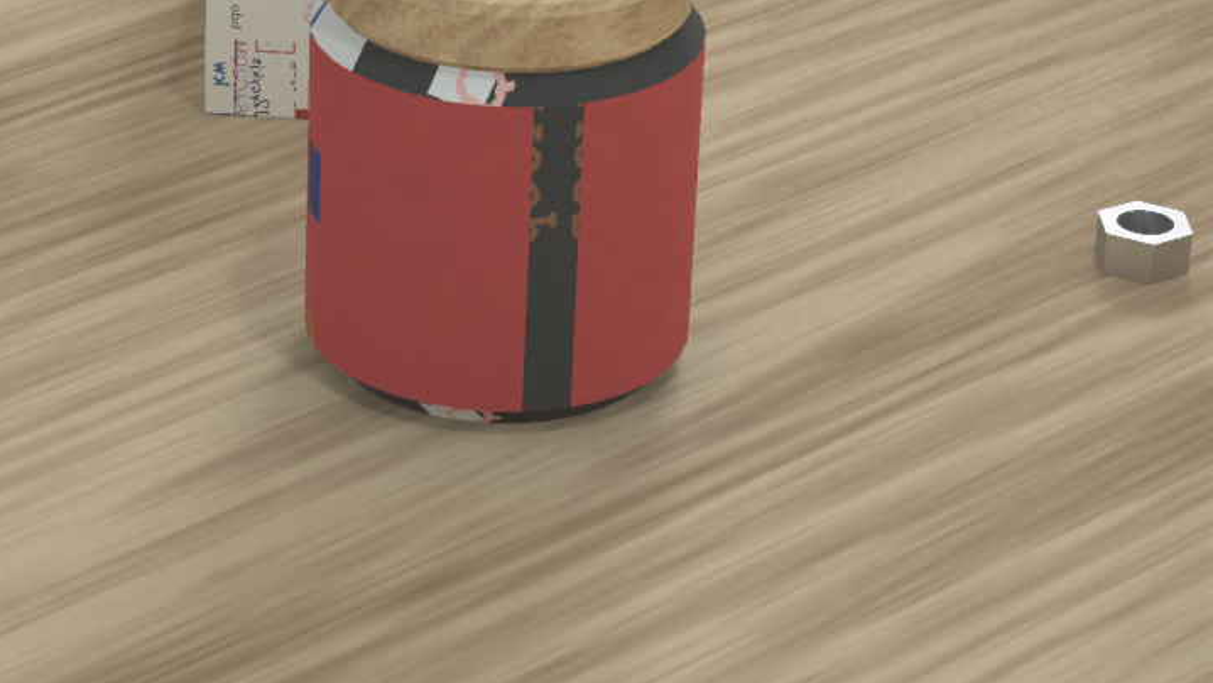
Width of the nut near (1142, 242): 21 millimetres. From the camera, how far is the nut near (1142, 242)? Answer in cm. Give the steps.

Real span = 2.1 cm, as given
Edge pixels: (1097, 238), (1189, 248)
Apparent span = √((1189 − 1097)² + (248 − 238)²) = 93 px
Focal length ≈ 4610 px
Distance = focal length × real span / apparent span = 4610 × 2.1 / 93 = 104.1 cm
